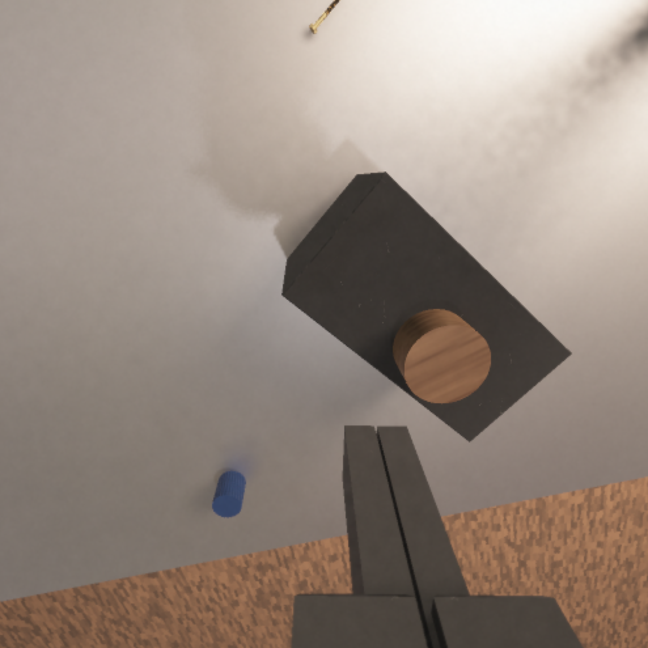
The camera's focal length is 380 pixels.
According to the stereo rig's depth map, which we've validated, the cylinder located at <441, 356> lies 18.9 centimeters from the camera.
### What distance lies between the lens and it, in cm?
No need to estimate: it's 18.9 centimeters.

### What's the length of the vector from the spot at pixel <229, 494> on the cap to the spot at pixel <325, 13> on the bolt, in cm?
It comes to 36.6 centimeters.

